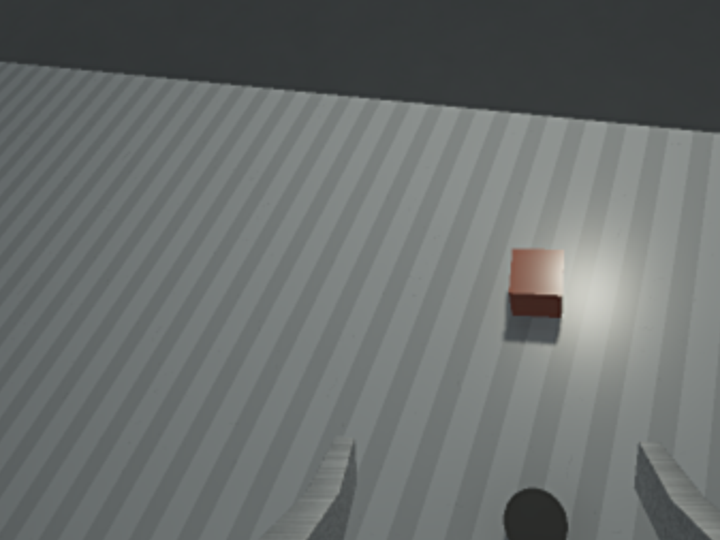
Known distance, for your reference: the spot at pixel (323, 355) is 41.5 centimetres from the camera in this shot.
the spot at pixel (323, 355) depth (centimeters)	41.5
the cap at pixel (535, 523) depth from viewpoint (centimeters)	29.2
